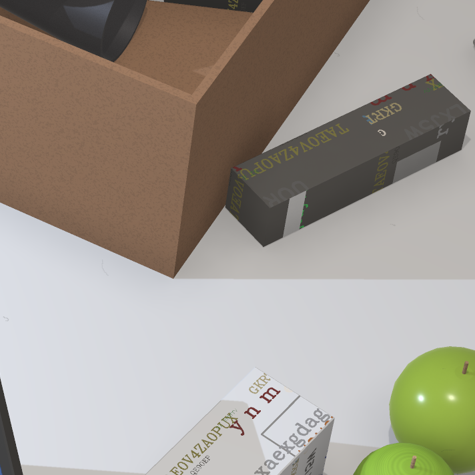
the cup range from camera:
1.8m
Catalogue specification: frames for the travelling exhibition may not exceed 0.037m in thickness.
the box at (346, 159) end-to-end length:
0.2m
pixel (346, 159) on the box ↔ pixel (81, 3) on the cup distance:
0.2m
